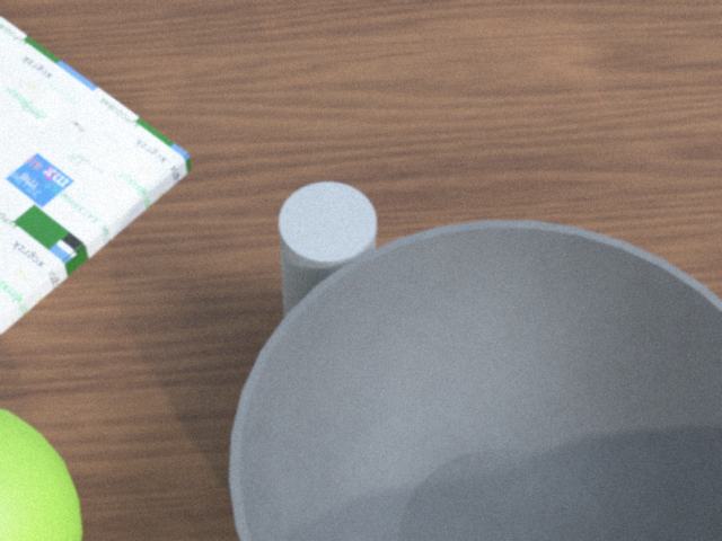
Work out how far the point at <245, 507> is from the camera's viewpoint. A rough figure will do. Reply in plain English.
It's about 47 cm away.

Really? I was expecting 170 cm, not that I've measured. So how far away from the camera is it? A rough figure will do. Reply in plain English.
Roughly 47 cm.

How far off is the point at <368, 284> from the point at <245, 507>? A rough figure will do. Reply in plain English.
Roughly 9 cm.

